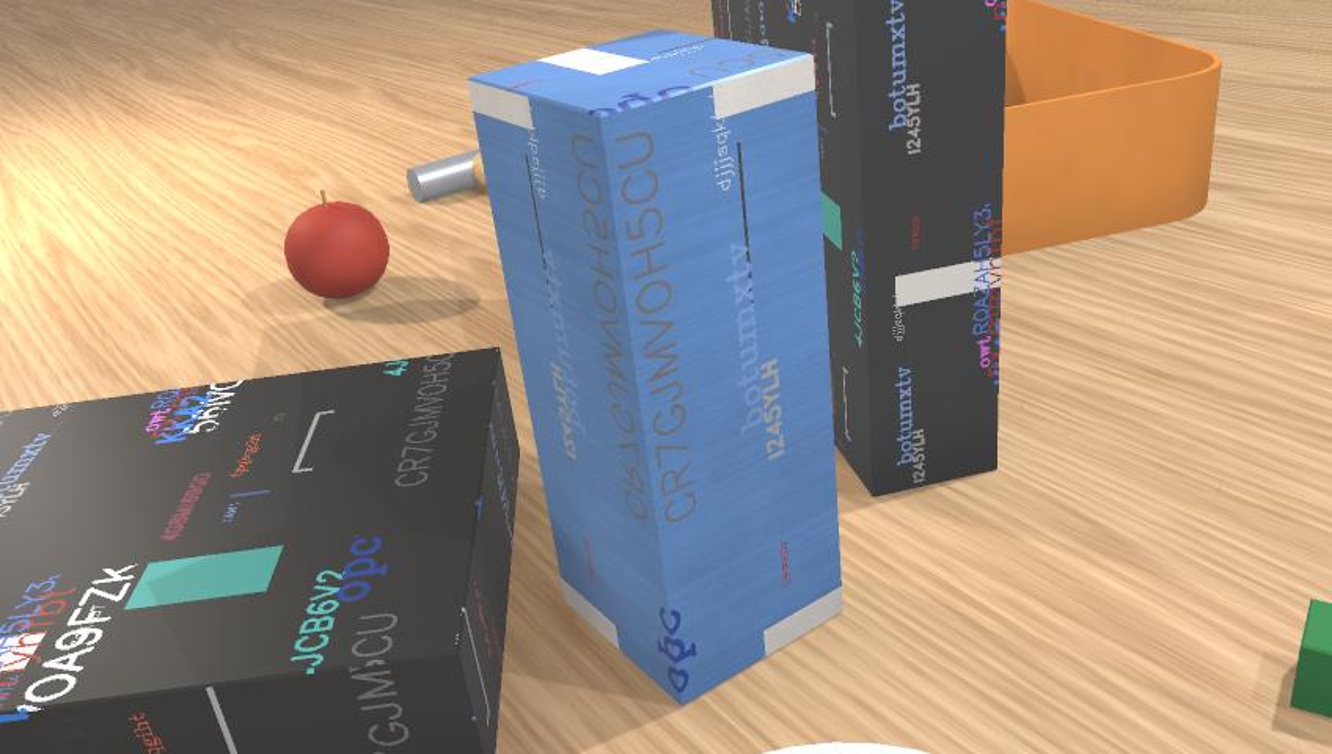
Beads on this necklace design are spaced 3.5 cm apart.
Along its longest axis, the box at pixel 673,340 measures 20.7 cm.
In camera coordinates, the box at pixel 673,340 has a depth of 32.9 cm.
